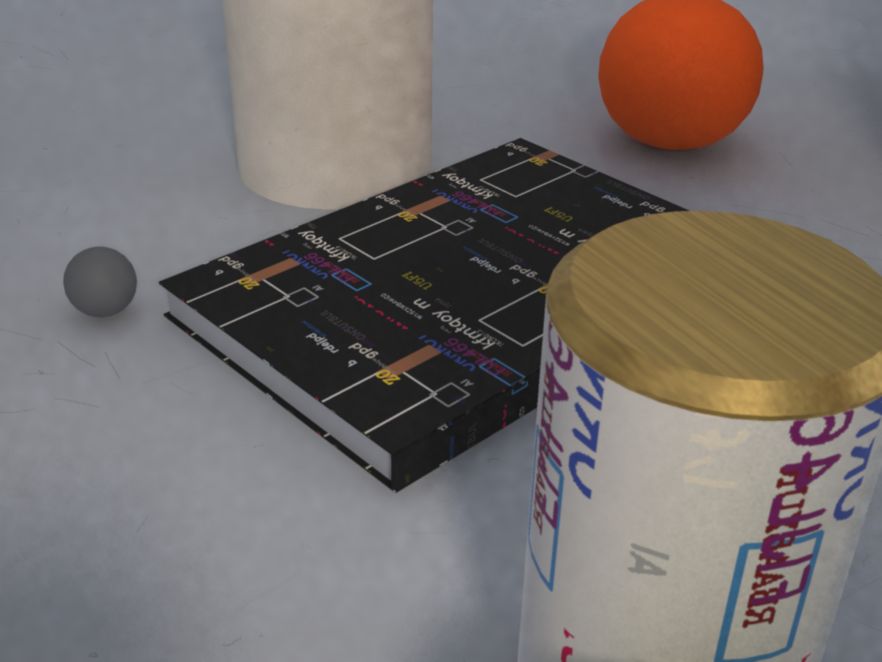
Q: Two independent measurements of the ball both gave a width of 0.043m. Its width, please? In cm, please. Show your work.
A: True size = 4.3 cm, as given
Answer: 4.3 cm
